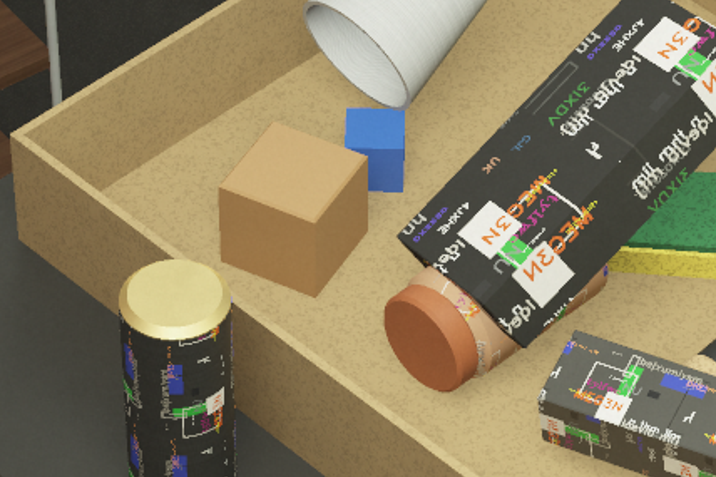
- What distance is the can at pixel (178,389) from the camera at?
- Around 1.79 m
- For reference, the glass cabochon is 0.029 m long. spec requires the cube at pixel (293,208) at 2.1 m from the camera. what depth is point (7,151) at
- Around 3.09 m
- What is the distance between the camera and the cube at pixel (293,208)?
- Around 1.93 m
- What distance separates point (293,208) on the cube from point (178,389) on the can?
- Around 0.17 m
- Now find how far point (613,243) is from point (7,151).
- Around 1.29 m
